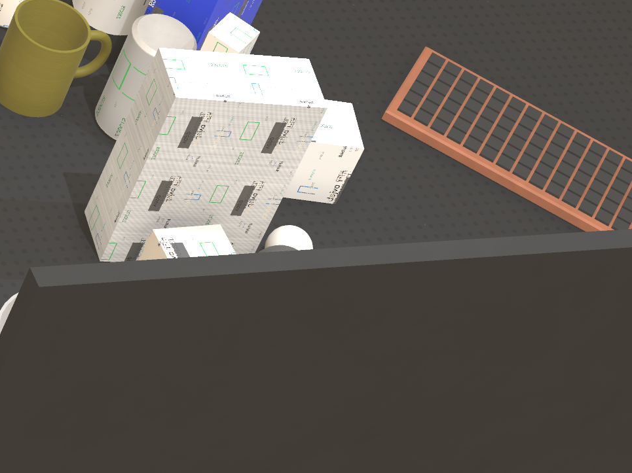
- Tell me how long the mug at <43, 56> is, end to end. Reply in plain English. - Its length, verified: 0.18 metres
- Along its longest axis, the mug at <43, 56> measures 0.18 metres.
